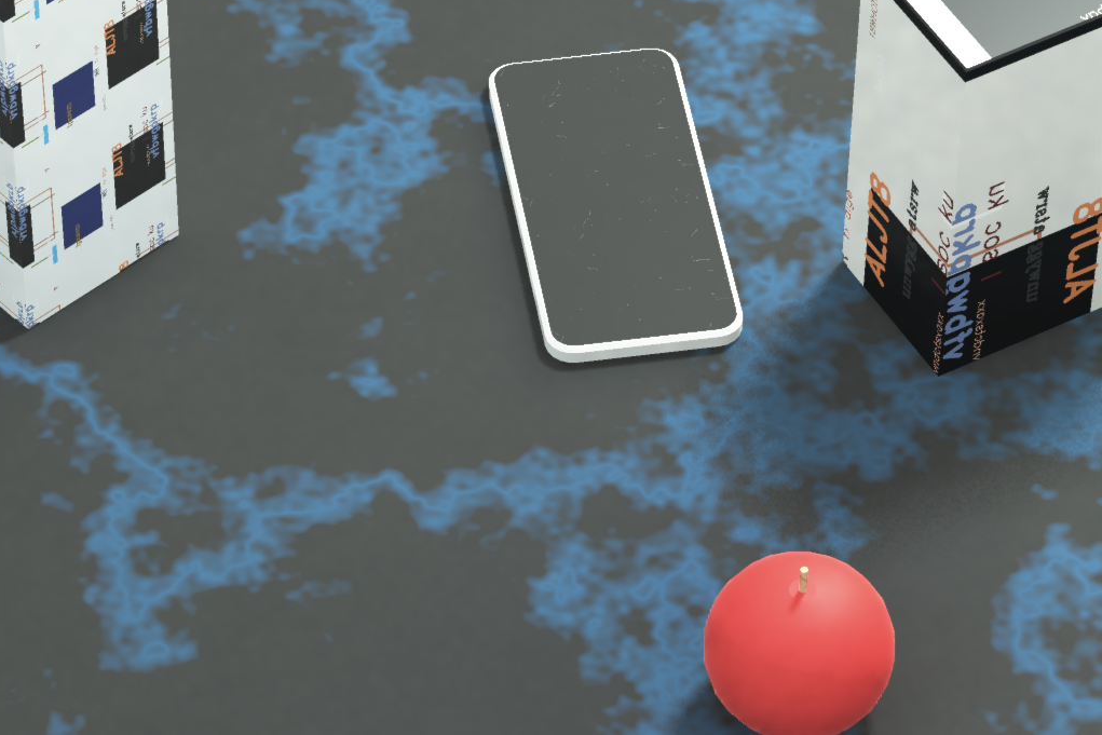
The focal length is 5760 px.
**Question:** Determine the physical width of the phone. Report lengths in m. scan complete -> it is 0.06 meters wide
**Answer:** The stated value is 0.06 meters.

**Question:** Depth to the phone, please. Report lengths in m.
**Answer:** 1.73 meters from the camera.

